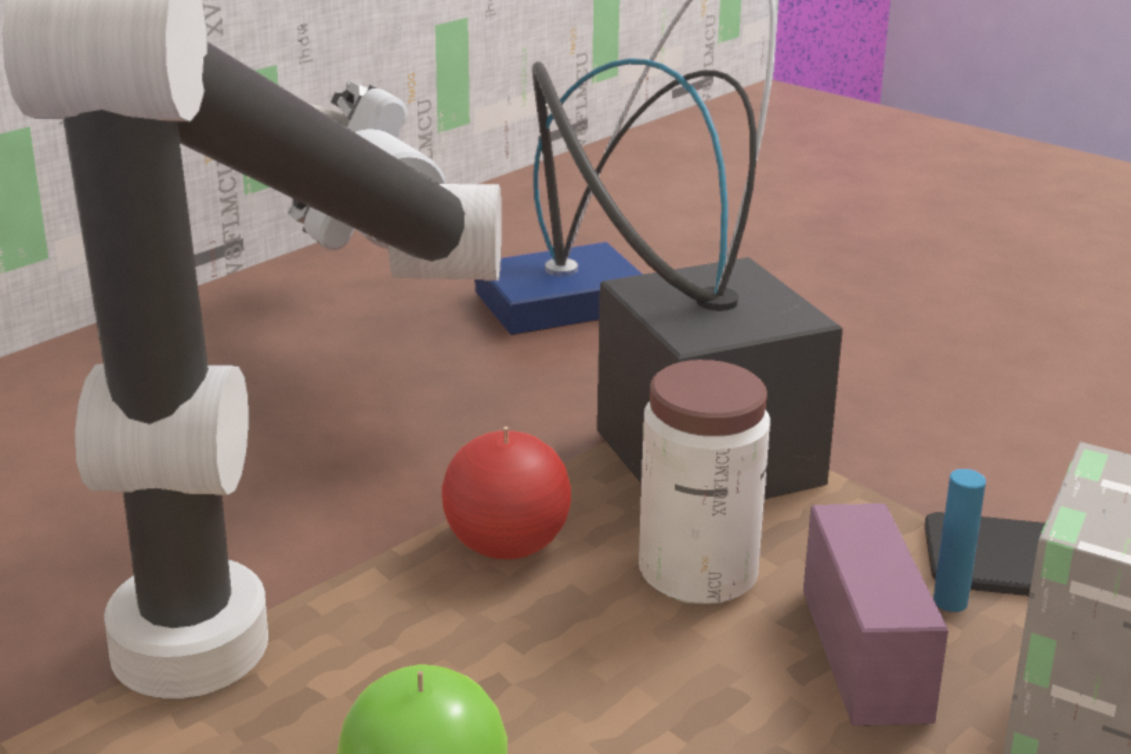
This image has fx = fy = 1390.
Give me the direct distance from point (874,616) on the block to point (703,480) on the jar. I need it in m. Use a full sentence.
Measured in 3D, the distance from point (874,616) on the block to point (703,480) on the jar is 0.117 metres.
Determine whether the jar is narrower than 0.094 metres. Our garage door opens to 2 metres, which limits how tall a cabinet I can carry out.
yes
